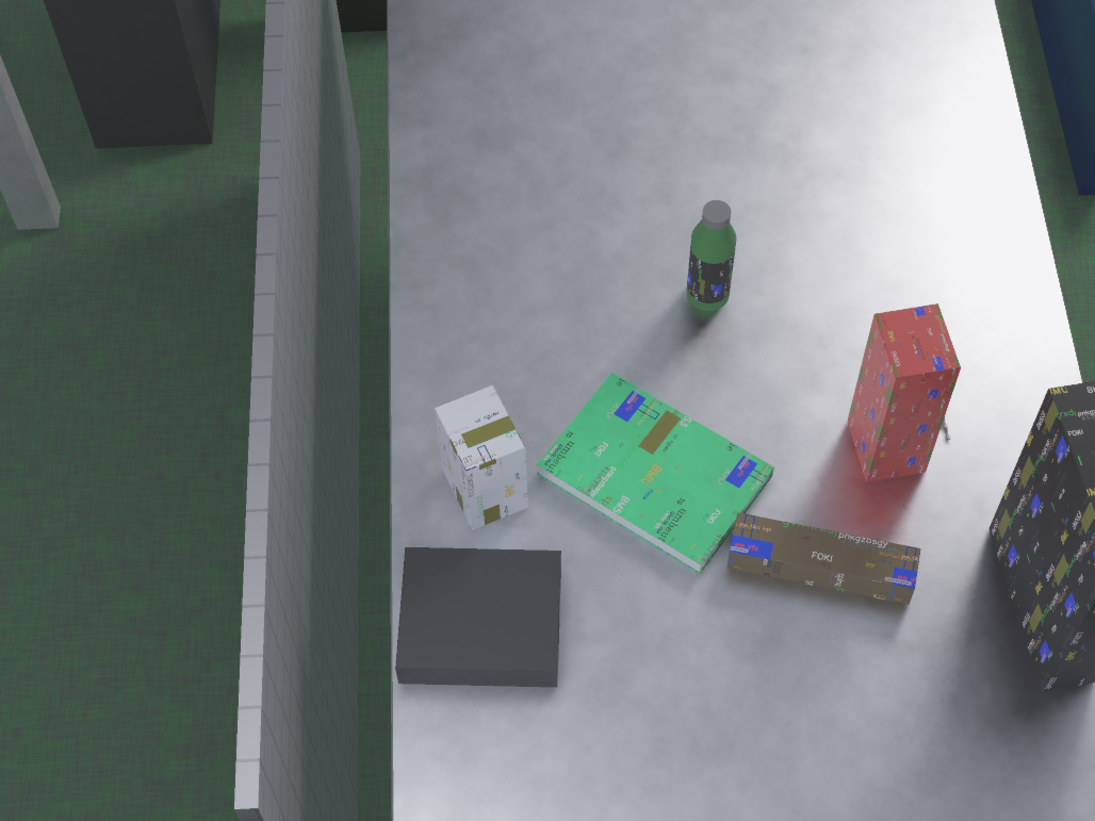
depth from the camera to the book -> 1.91m
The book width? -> 0.2m
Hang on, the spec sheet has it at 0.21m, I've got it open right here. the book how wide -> 0.21m
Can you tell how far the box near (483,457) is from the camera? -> 1.85m
